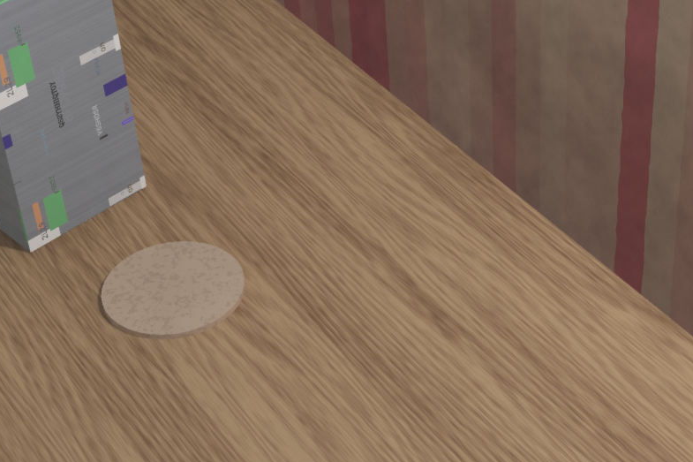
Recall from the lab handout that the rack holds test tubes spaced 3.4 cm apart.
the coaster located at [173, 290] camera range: 98.3 cm
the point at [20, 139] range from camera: 98.2 cm
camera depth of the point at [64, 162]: 101.4 cm
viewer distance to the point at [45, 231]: 102.8 cm
